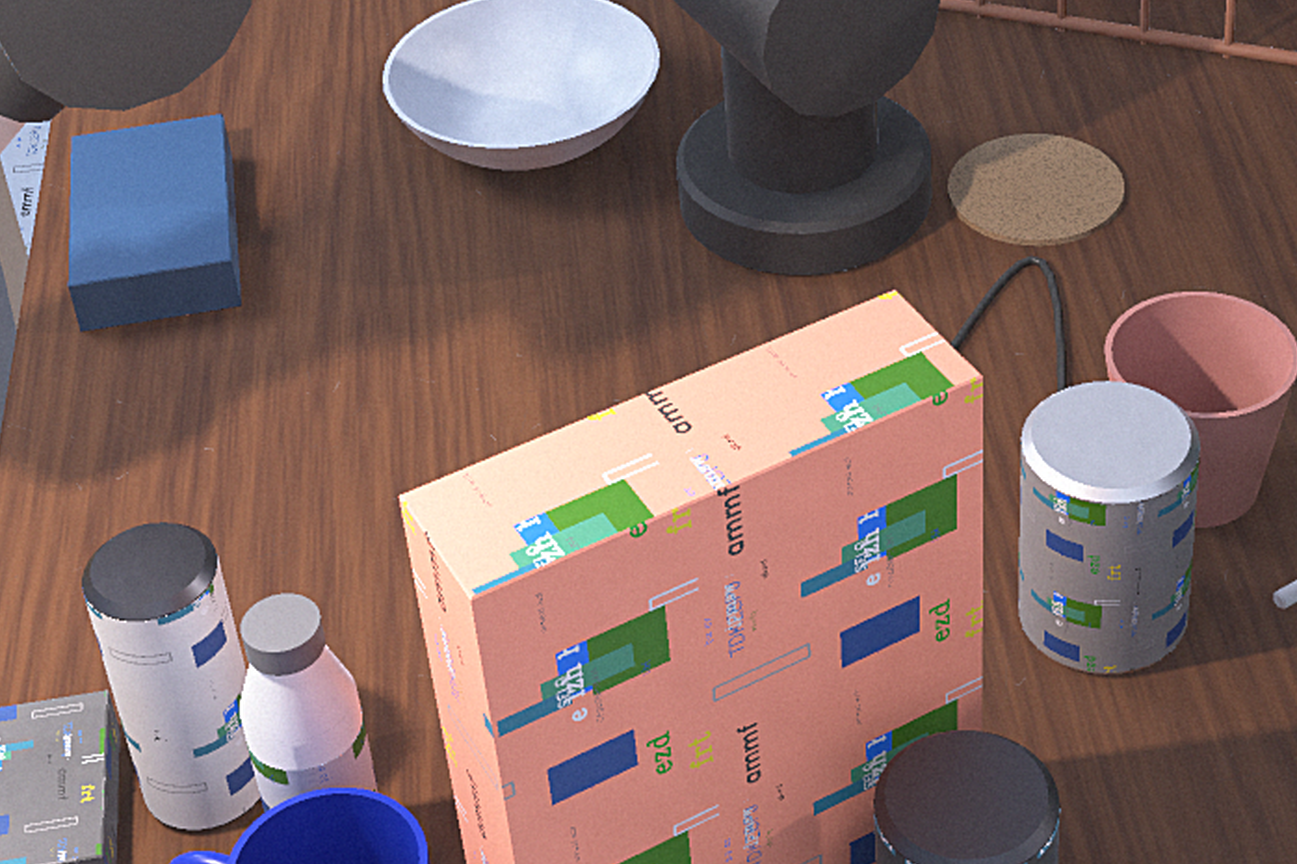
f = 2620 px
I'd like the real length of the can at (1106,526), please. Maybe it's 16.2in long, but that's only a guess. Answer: 5in
